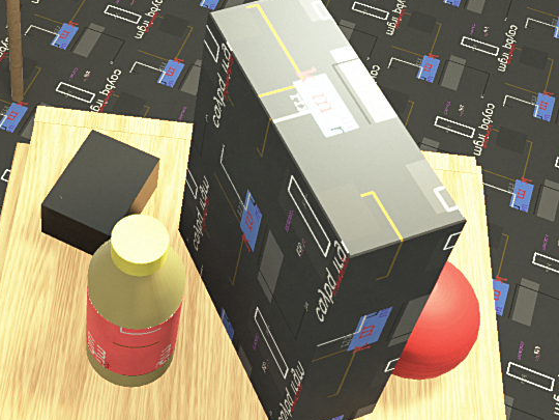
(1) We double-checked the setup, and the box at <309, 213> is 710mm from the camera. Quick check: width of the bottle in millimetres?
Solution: 70mm
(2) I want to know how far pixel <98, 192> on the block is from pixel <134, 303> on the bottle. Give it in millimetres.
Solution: 174mm
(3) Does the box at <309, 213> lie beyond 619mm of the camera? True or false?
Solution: true
